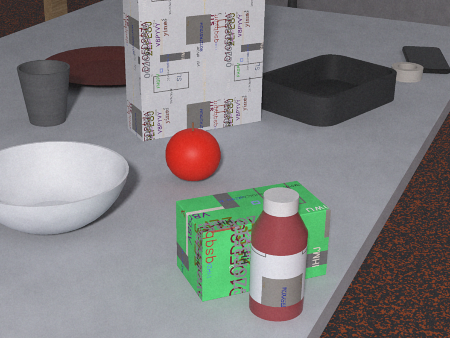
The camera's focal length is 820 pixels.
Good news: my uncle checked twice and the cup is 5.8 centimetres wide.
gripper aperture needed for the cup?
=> 5.8 centimetres wide.
